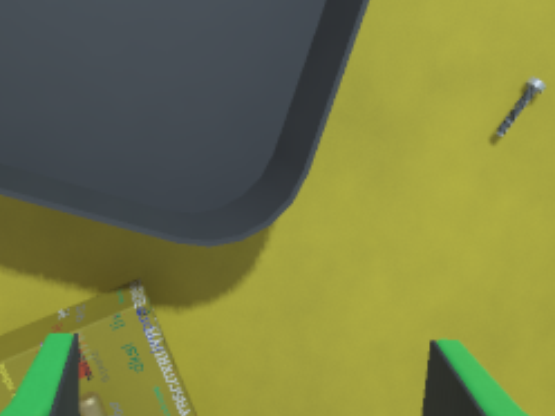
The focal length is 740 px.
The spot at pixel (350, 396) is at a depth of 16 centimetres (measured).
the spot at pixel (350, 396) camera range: 16 centimetres.
